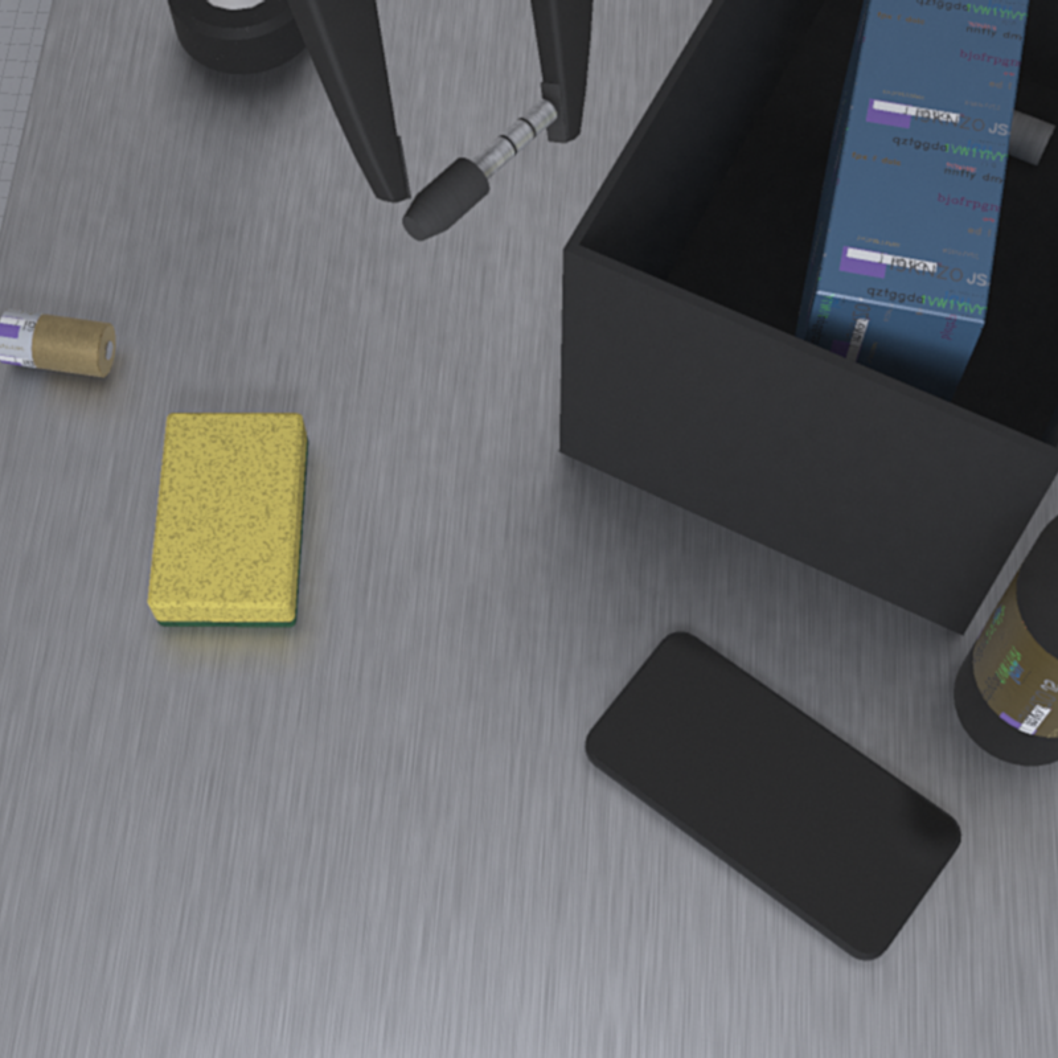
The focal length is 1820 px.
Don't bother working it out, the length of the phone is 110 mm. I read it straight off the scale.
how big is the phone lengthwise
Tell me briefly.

110 mm end to end.

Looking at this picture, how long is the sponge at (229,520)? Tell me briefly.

72 mm.

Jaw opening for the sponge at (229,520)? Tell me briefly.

48 mm

